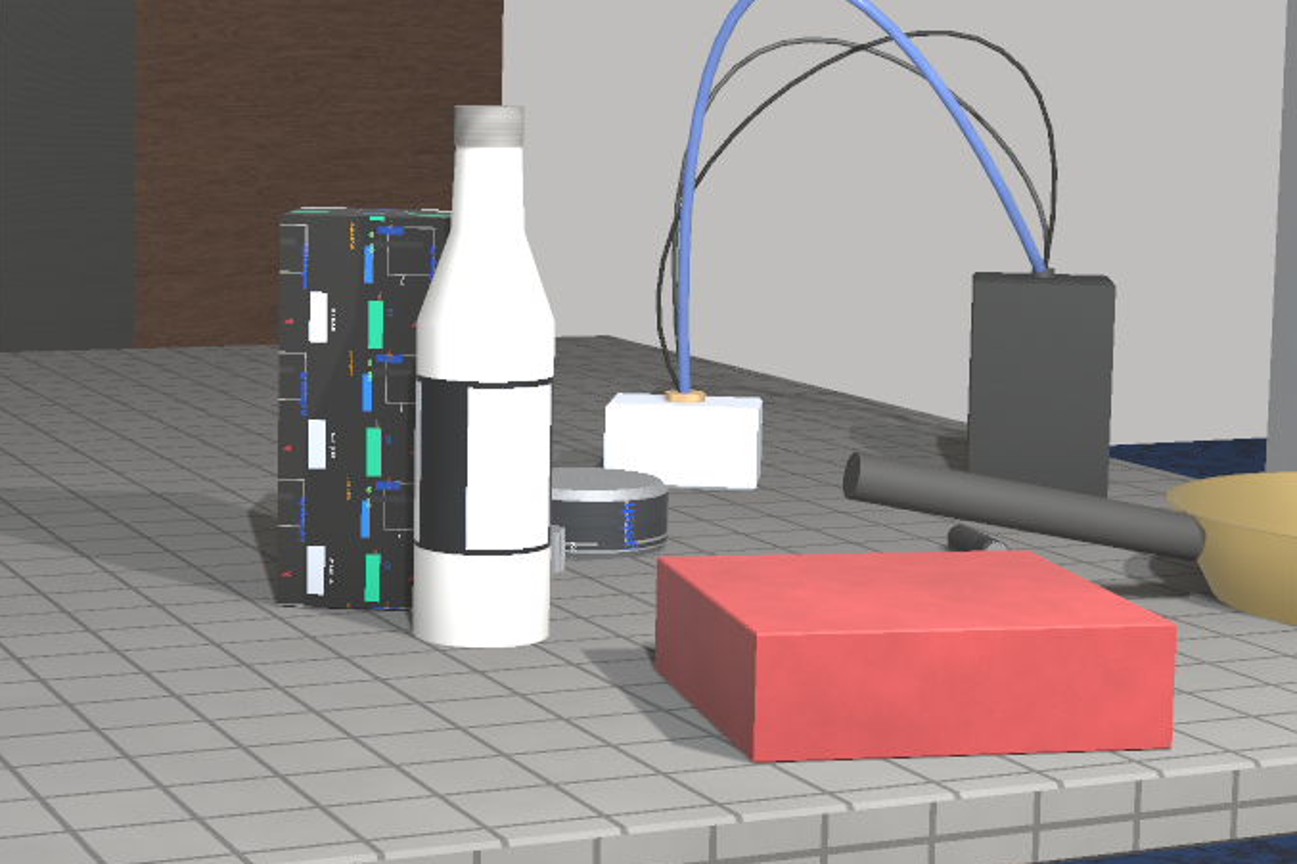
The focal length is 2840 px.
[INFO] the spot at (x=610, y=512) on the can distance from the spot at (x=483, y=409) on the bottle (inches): 9.1
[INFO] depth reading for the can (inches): 56.2
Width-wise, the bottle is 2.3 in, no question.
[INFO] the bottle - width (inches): 2.3
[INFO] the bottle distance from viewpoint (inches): 47.6
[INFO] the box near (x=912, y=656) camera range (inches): 40.9
